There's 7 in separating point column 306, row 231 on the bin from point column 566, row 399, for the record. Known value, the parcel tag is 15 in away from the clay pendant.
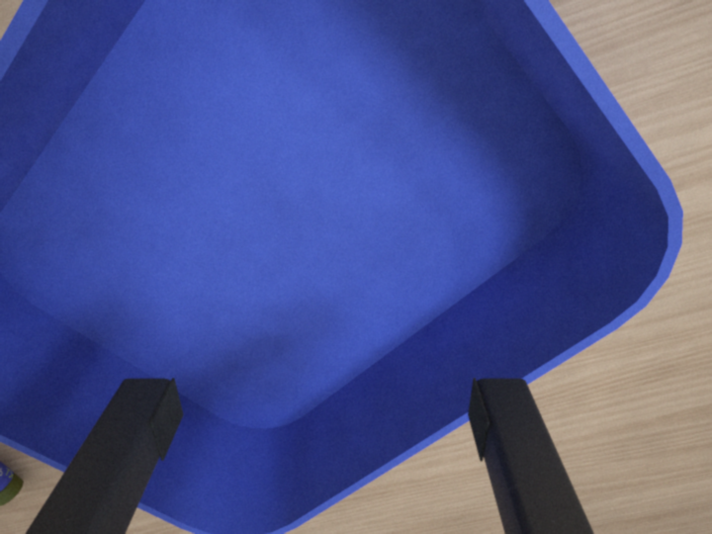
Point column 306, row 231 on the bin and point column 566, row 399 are 7 in apart.
